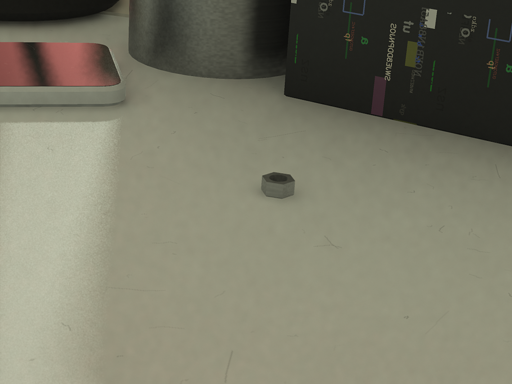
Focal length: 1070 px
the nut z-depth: 34 cm
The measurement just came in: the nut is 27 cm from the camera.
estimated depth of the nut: 27 cm
